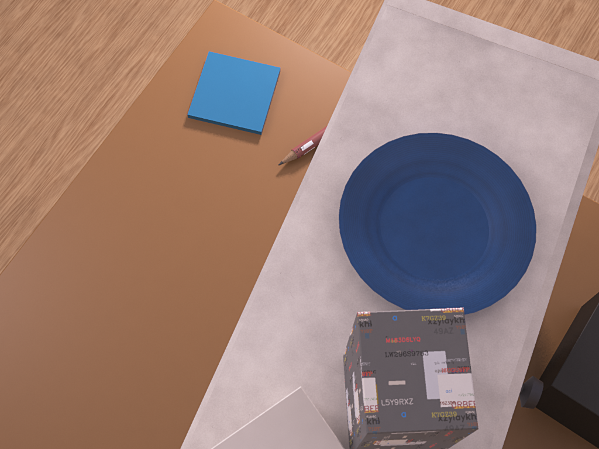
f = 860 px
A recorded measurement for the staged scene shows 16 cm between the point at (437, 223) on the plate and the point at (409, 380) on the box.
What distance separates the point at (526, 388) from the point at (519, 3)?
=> 124.5 cm
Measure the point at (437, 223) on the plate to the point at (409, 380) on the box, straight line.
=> 16 cm
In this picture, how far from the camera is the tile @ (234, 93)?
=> 90.5 cm
